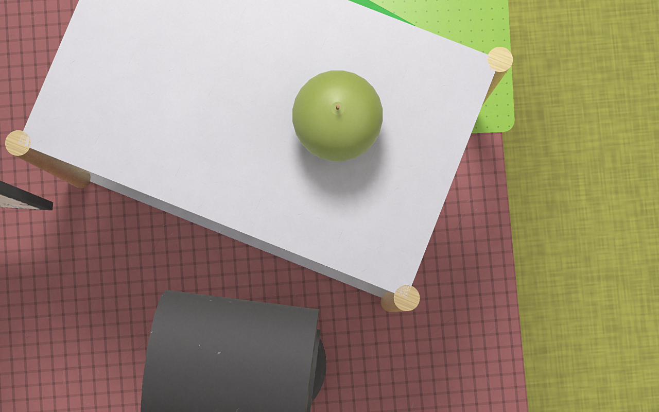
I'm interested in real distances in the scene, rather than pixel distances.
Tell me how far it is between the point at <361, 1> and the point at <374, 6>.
1.4 cm

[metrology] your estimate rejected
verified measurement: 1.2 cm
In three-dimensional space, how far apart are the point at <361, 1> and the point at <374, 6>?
1.2 cm

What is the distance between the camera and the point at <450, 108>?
81 cm

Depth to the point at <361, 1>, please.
98.1 cm

